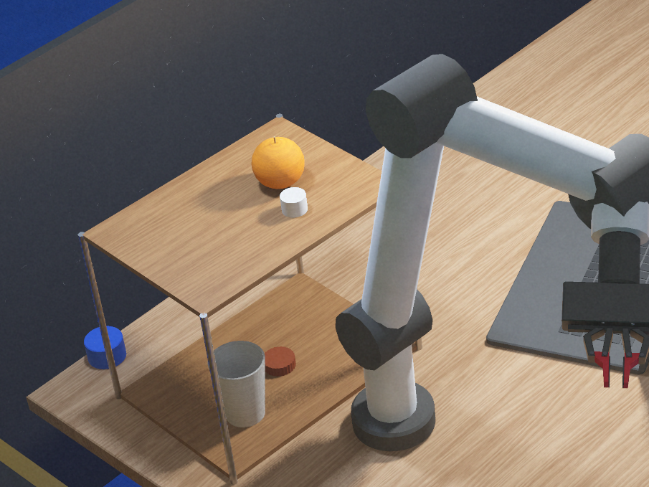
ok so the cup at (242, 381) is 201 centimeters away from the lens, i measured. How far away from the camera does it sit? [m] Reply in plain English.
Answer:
The camera is 2.01 meters from the cup at (242, 381).
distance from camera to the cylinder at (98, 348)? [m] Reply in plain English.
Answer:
That's 2.16 meters.
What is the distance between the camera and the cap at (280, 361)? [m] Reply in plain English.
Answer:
The depth is 2.13 meters.
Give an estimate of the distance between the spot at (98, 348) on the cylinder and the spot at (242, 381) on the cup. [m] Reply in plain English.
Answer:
Straight line: 0.24 meters.
